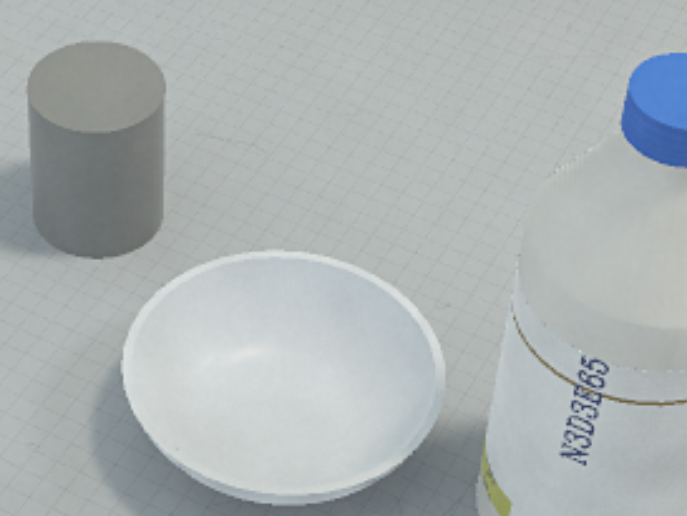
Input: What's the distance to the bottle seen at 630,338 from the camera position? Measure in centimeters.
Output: Estimated at 57.2 cm.
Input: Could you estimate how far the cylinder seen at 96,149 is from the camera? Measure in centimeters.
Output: The cylinder seen at 96,149 sits about 70 cm away.
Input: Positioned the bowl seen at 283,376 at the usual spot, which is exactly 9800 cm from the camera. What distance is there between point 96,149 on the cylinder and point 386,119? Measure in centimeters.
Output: About 13.9 cm apart.
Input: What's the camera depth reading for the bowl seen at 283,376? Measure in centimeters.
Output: 9800 cm can't be right. It looks like about 70 cm.
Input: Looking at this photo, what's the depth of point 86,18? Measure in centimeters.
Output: Maybe 82.7 cm.
